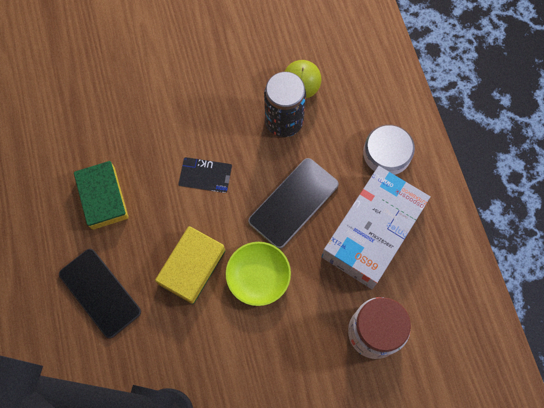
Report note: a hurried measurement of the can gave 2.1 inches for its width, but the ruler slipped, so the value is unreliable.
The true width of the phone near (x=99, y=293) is 2.7 inches.
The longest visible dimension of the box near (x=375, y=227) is 7 inches.
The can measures 3.4 inches across.
